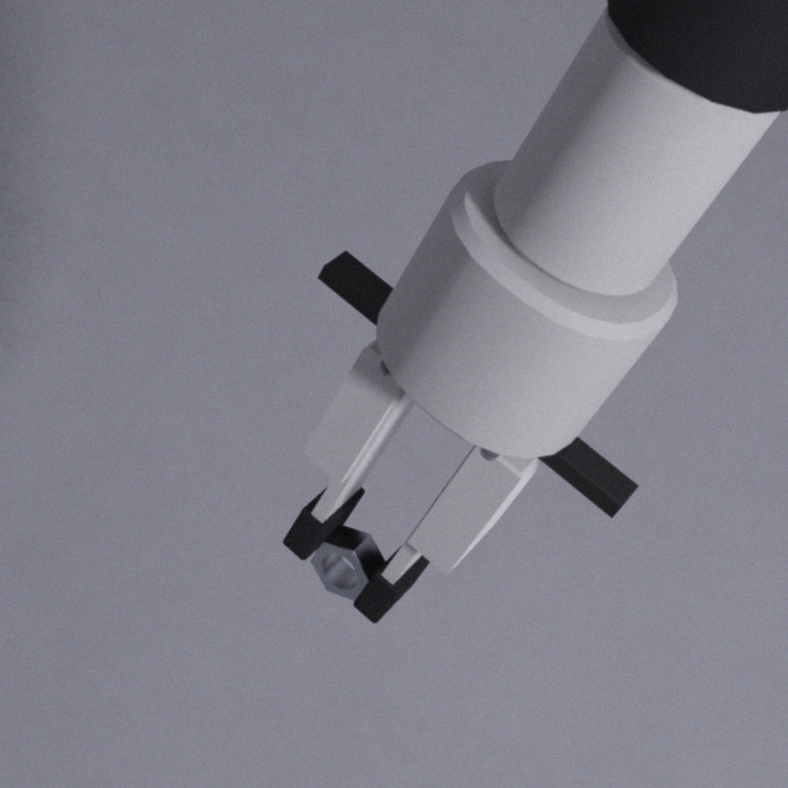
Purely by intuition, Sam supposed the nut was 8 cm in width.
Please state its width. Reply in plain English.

About 1.8 cm.

